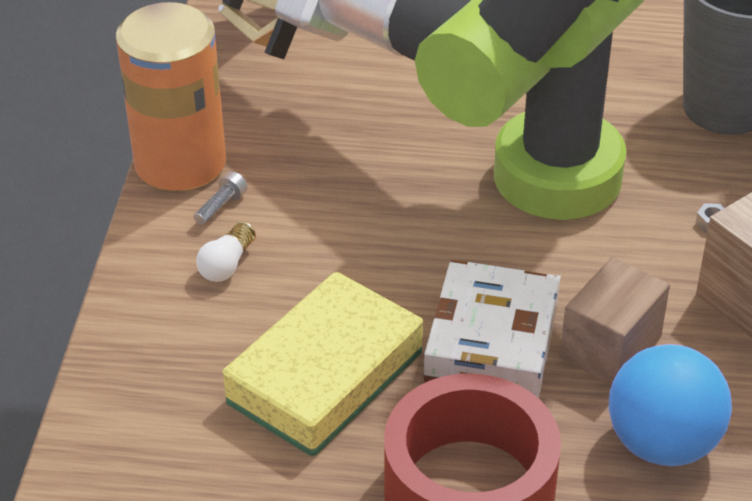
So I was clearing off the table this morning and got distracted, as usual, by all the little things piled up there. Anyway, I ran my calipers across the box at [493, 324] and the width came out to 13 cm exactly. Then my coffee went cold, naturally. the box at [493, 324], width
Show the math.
Physical size = 13.0 cm (as stated)
There's nothing to calculate: the width is 13.0 cm.
